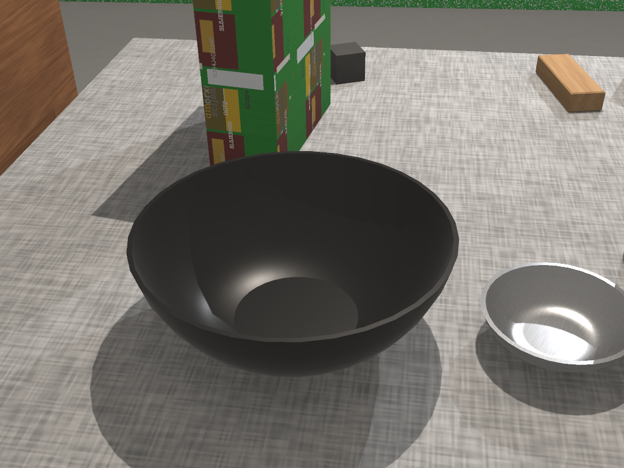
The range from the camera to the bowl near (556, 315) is 48 cm.
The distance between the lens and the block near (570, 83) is 73.7 cm.
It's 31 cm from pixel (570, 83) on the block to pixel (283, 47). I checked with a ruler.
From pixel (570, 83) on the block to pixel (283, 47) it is 31 cm.
